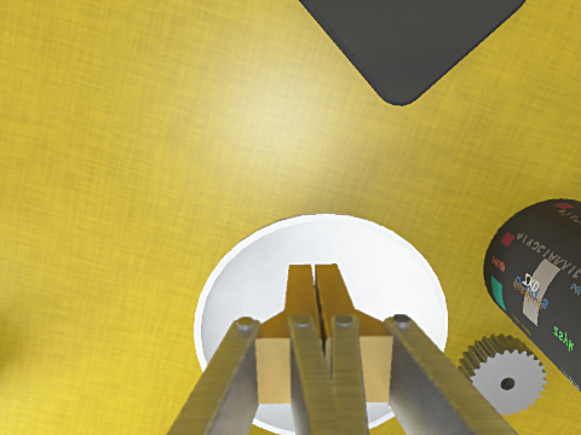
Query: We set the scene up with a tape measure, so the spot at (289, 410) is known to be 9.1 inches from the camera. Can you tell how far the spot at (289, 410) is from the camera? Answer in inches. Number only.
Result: 9.1
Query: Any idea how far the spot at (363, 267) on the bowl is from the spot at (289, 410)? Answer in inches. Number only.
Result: 3
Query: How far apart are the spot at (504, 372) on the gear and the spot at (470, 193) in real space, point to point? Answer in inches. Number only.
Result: 3.5
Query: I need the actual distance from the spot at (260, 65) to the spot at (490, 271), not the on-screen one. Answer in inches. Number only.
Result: 5.4
